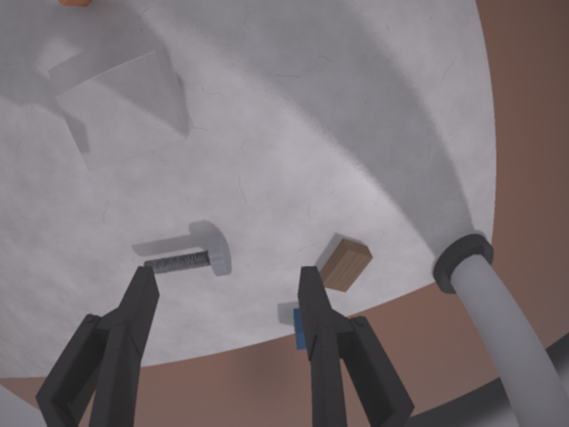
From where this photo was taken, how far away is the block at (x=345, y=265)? The depth at the block at (x=345, y=265) is 12.4 inches.
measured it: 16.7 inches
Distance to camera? The depth at the block at (x=345, y=265) is 16.7 inches.
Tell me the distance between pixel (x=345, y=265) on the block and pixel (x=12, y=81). From pixel (x=345, y=265) on the block to pixel (x=12, y=81) it is 20 inches.
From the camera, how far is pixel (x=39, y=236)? The range from the camera to pixel (x=39, y=236) is 14.6 inches.
